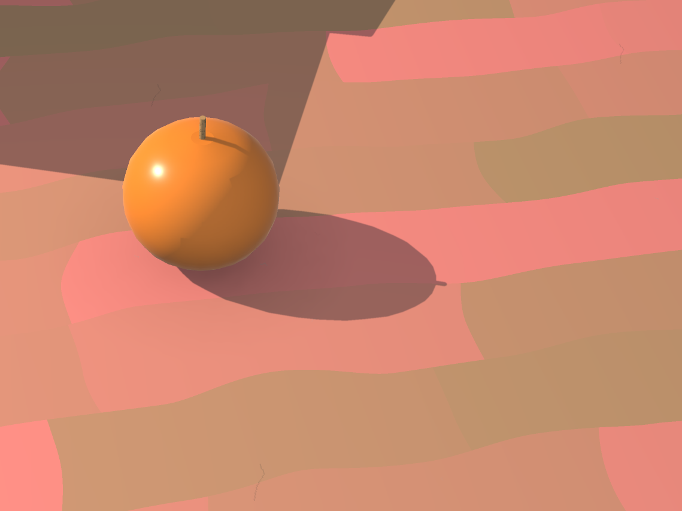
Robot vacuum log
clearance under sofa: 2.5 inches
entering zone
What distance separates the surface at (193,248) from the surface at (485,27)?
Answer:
9.8 inches
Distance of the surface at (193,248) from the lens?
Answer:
24.7 inches
